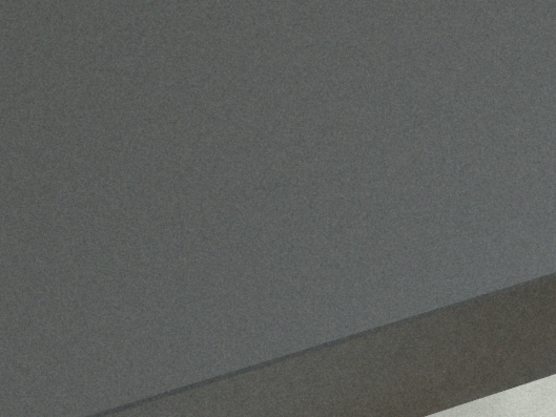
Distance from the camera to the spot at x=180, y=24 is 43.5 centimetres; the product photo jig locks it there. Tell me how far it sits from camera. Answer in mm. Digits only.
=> 435
